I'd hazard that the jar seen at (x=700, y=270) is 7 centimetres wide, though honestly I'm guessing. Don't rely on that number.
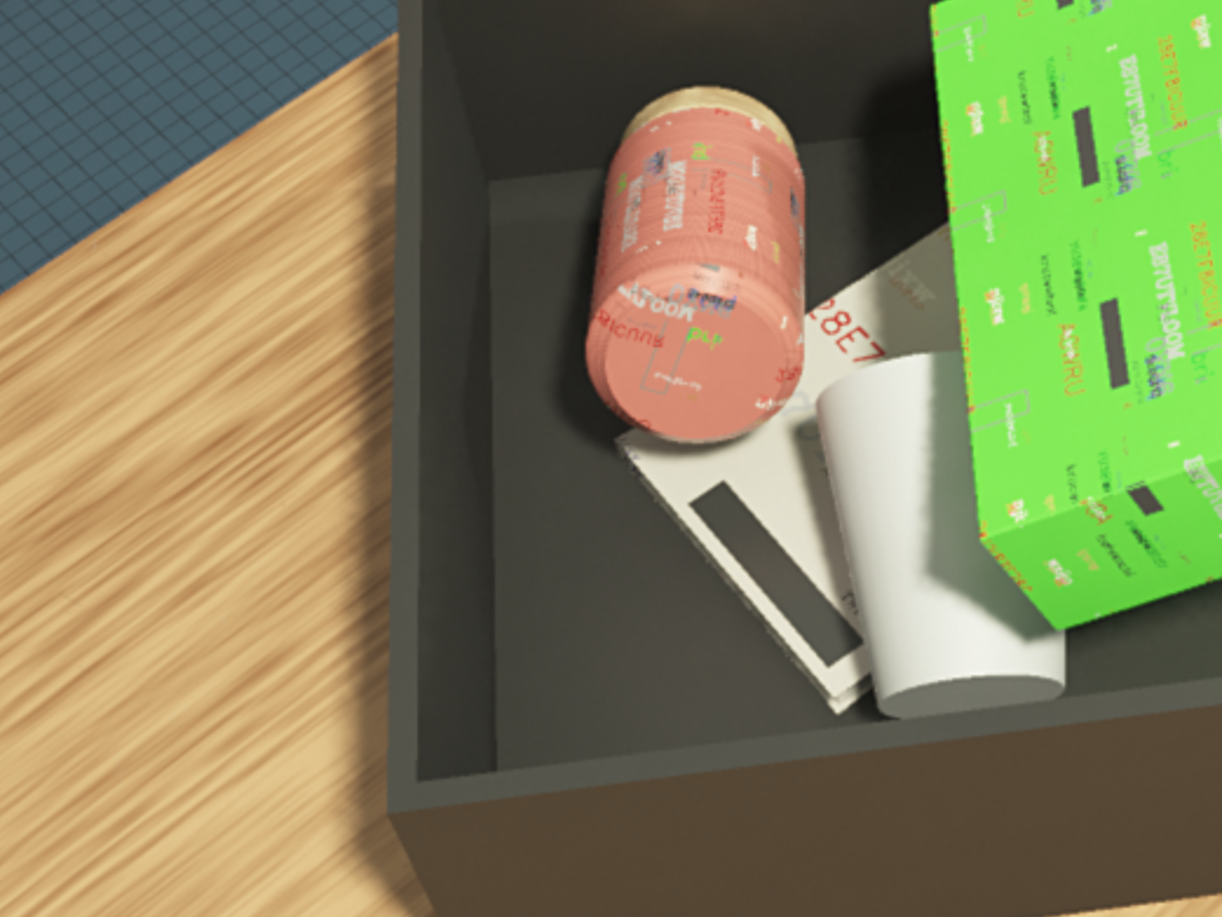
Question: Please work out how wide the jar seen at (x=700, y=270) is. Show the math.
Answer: Depth ~ 82.4 cm
Edge pixels: (596, 265), (803, 265)
Apparent size = 803 - 596 = 207 px
Focal length ~ 2710 px
Actual size = depth * apparent size / focal length = 82.4 * 207 / 2710 = 6.3 cm
